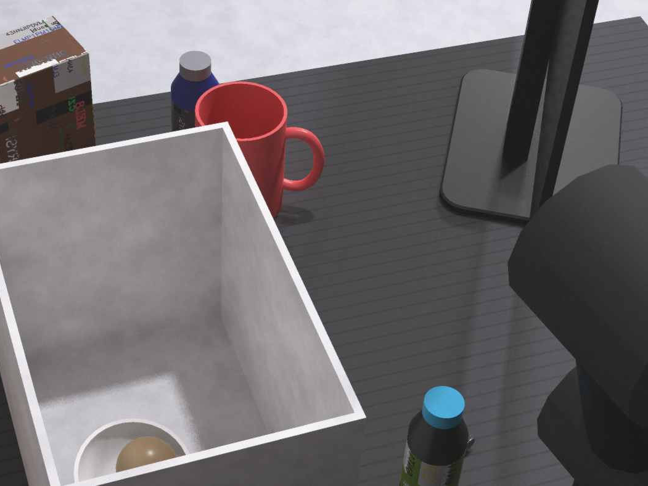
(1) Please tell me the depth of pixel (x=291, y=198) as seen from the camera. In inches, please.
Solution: Approx. 53.3 in.
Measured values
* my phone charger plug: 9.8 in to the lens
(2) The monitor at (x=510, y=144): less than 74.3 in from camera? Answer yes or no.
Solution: Yes.
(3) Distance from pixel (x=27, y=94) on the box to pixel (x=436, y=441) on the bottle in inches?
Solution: Approx. 18.8 in.
